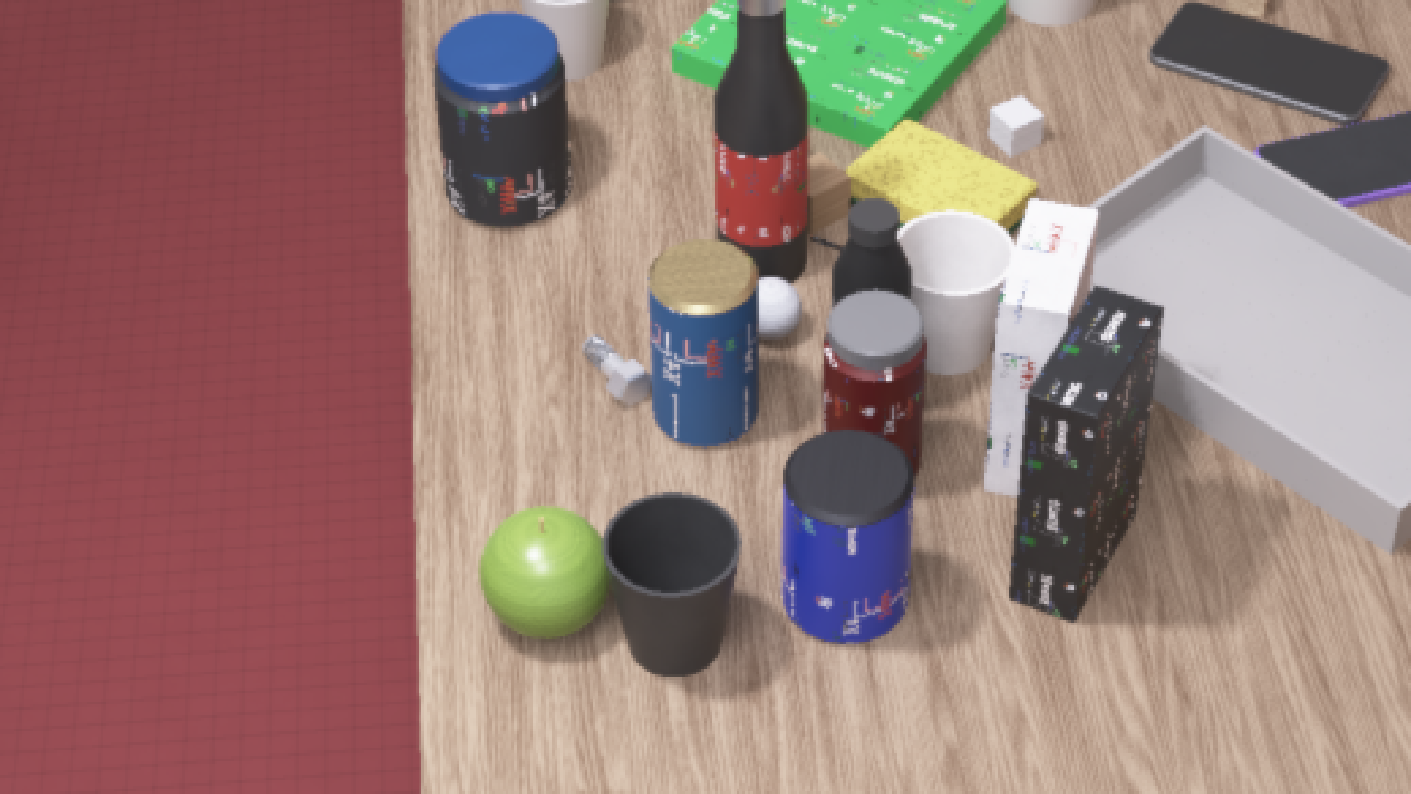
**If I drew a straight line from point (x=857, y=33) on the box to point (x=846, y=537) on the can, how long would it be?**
0.55 m

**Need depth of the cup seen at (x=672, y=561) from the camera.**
1.68 m

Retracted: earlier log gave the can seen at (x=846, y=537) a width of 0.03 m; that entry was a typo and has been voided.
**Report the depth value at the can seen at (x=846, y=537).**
1.6 m

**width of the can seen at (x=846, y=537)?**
0.07 m

